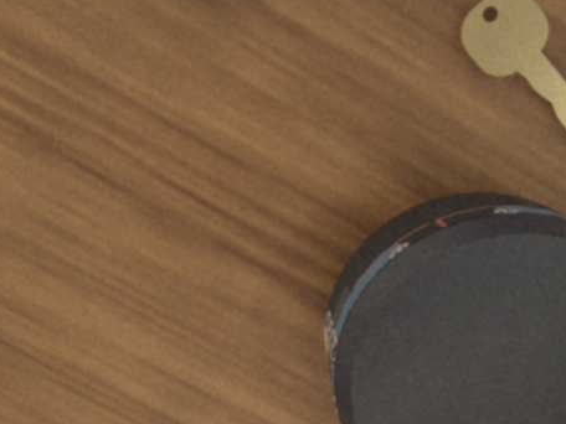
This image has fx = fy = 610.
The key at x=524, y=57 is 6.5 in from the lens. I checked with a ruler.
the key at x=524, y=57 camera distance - 6.5 in
